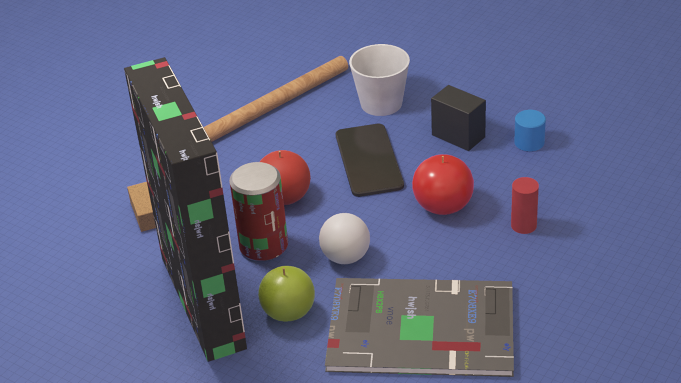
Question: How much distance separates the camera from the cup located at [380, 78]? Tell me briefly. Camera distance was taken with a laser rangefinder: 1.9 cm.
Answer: That 1.9 cm doesn't fit this picture. I'd estimate 1.89 m.

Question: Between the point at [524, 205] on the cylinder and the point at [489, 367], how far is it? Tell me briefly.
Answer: I get 0.26 m.

